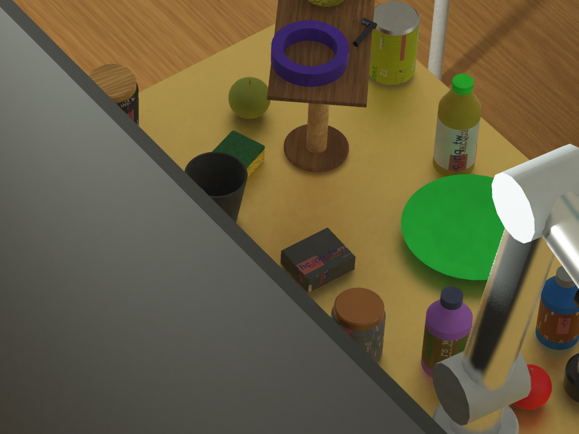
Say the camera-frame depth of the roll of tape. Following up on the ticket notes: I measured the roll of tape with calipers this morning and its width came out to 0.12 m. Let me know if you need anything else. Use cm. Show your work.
True size = 12.0 cm (from the question)
Opposite edges: (271, 53), (348, 53)
Apparent size = 348 − 271 = 77 px
Focal length ≈ 2690 px
Distance = focal length × true size / apparent size = 2690 × 12.0 / 77 = 419.2 cm
